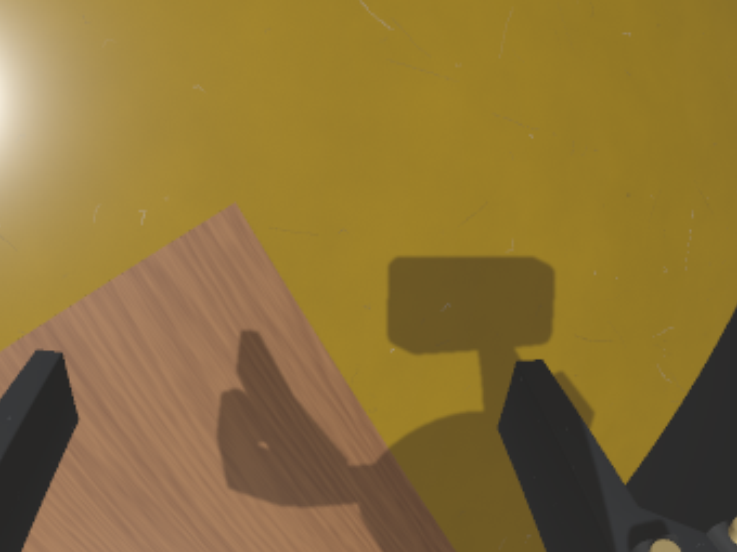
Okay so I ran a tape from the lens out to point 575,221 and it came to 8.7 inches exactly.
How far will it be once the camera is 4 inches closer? 4.7 inches
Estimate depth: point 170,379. 6.8 inches
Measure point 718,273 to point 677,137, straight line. 3.2 inches
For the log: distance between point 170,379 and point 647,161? 8.6 inches
